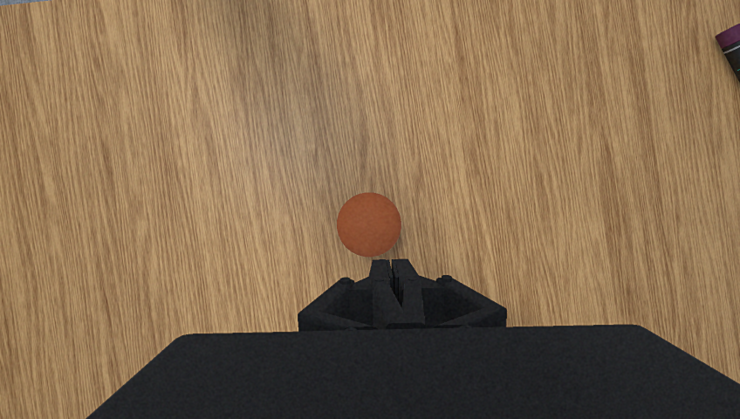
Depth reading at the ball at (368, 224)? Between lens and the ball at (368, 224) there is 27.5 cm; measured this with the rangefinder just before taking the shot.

27.5 cm.

